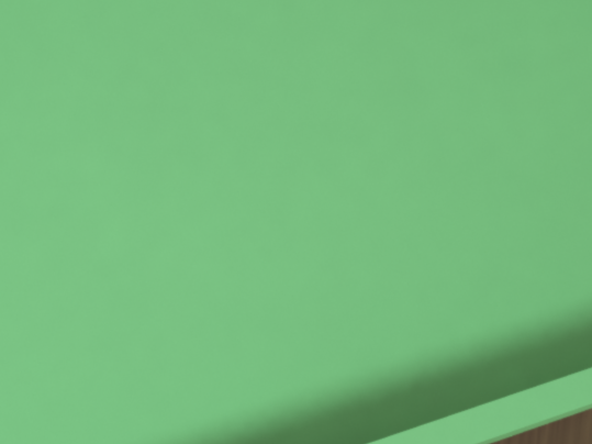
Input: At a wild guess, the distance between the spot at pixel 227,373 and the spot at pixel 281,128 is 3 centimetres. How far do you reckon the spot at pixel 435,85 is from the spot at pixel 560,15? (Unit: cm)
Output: 3.9cm.
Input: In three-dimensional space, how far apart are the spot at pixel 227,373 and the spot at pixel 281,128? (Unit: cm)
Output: 5.9cm.
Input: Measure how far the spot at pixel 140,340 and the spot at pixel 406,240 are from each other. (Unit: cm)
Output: 6.6cm.
